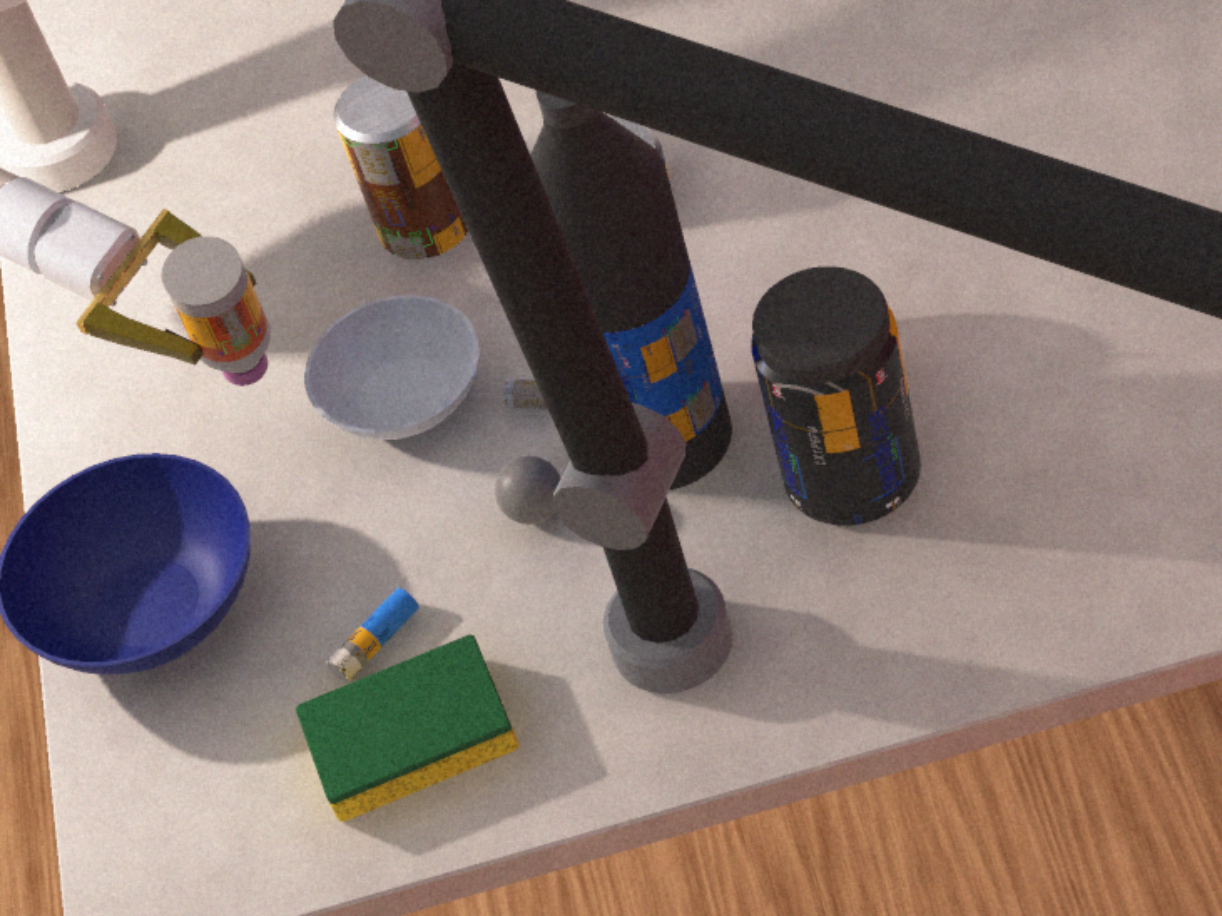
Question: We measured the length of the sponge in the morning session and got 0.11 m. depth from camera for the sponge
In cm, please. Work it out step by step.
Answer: Actual size ≈ 11.0 cm (given)
Opposite edges: (316, 765), (496, 691)
Size in the image = √((496 − 316)² + (765 − 691)²) = 195 px
Focal length ≈ 2850 px
Distance = focal length × actual size ÷ size in the image = 2850 × 11.0 ÷ 195 = 160.8 cm
